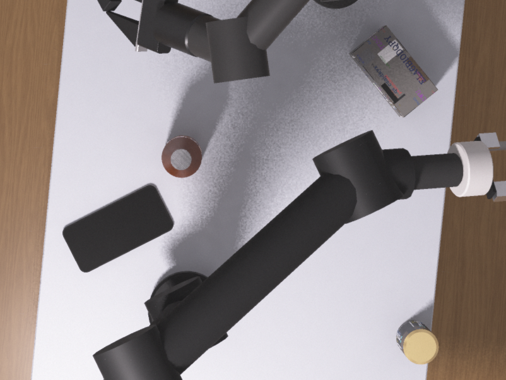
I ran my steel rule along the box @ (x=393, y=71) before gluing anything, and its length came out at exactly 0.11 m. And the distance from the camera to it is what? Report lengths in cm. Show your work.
Physical size = 11.0 cm (given)
Edge pixels: (367, 39), (420, 104)
Size in the image = sqrt((420 - 367)^2 + (104 - 39)^2) = 84 px
Focal length ≈ 2260 px
Depth = focal length * physical size / size in the image = 2260 * 11.0 / 84 = 296.0 cm
